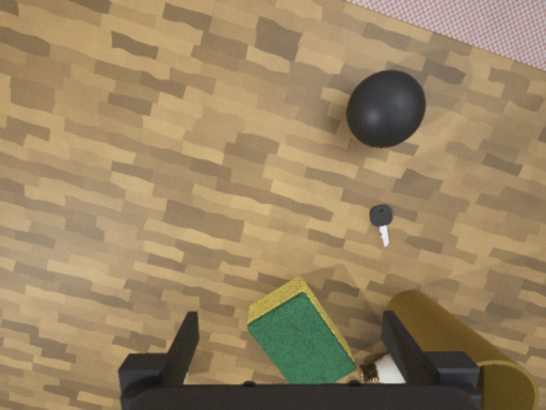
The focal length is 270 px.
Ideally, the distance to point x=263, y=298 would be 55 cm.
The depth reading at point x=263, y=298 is 27.2 cm.
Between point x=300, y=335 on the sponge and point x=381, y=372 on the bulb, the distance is 10 cm.
